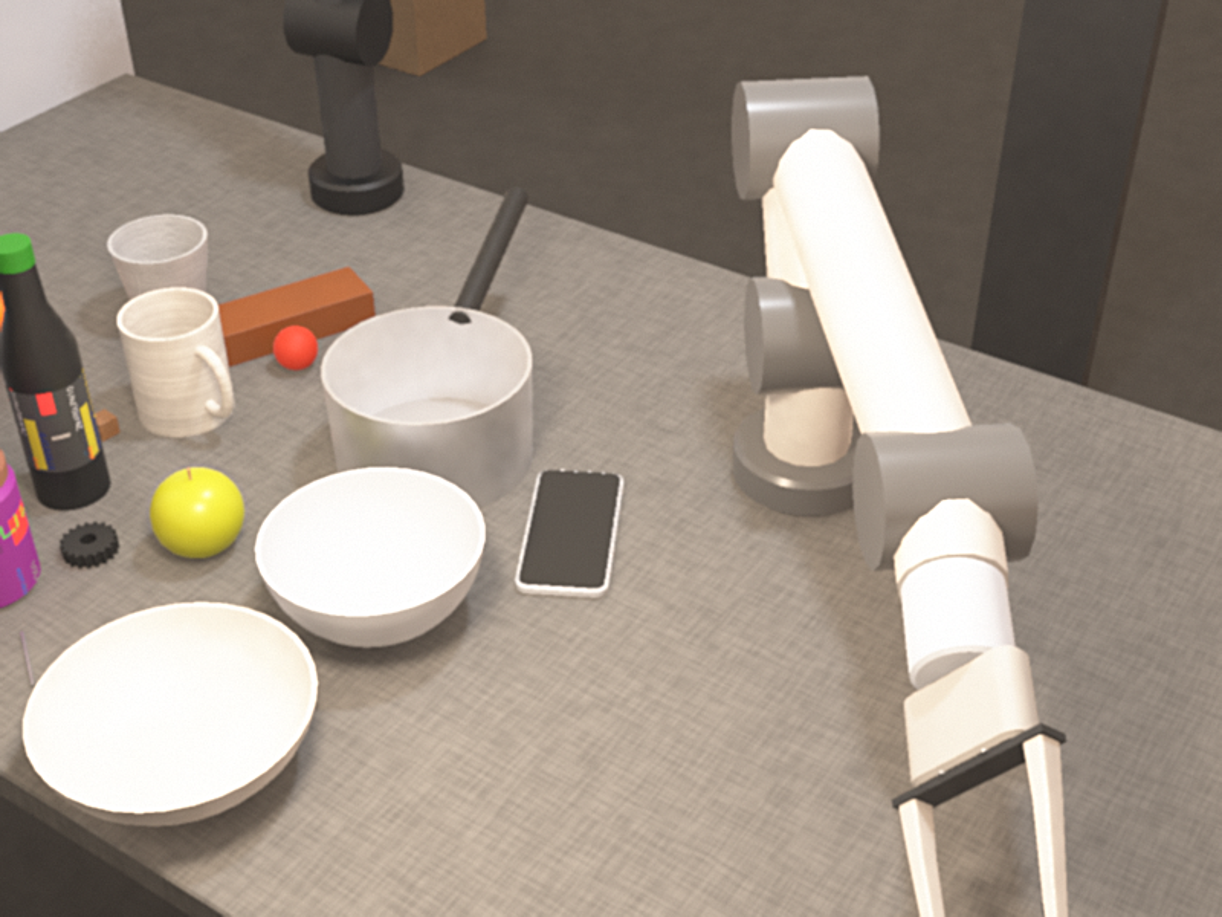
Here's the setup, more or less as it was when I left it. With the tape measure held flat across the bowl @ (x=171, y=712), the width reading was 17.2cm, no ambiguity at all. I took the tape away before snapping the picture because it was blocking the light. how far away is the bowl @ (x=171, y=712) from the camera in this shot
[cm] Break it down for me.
Real size ≈ 17.2 cm, as given
Endpoints: (30, 755), (315, 674)
Size in pixels = √((315 − 30)² + (755 − 674)²) = 296 px
Focal length ≈ 1630 px
Depth = focal length × real size / size in pixels = 1630 × 17.2 / 296 = 94.7 cm
